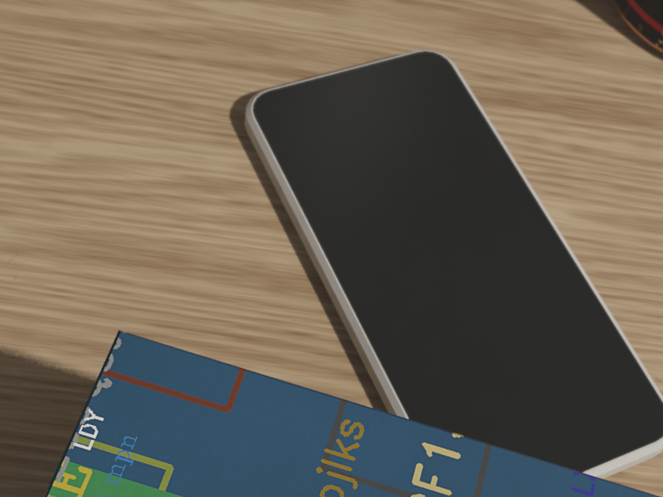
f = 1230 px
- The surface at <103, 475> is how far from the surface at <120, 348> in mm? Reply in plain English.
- The 3D distance between the surface at <120, 348> and the surface at <103, 475> comes to 29 millimeters.
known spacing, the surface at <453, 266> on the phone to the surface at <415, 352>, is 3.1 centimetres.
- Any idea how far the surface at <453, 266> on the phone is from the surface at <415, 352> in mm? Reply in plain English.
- The 3D distance between the surface at <453, 266> on the phone and the surface at <415, 352> comes to 31 millimeters.
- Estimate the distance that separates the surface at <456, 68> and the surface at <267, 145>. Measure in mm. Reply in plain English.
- Measured point to point, the surface at <456, 68> and the surface at <267, 145> are 71 millimeters apart.
